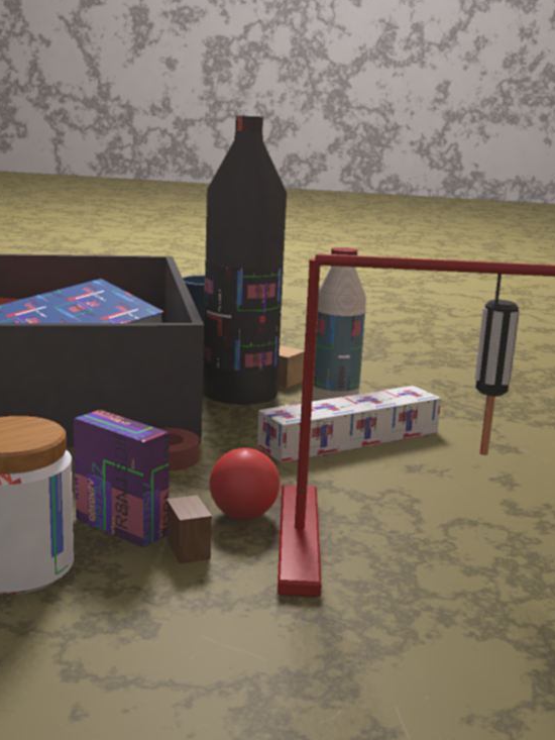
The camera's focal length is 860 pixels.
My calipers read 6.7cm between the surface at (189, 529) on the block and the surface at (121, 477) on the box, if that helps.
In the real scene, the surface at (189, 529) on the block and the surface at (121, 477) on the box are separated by 6.7cm, point to point.
